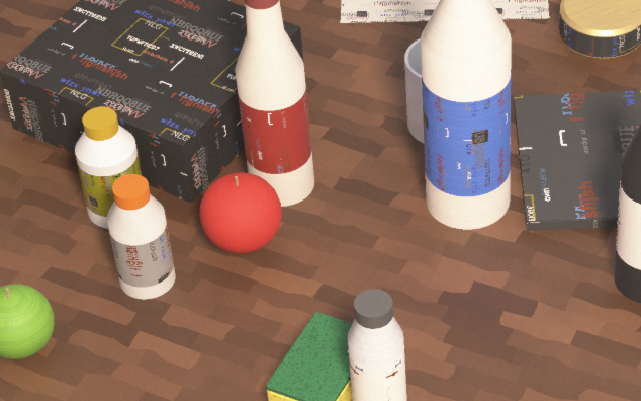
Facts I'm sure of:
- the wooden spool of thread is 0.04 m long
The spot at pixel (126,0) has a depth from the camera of 1.84 m.
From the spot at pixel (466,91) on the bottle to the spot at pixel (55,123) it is 0.42 m.
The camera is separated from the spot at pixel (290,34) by 1.79 m.
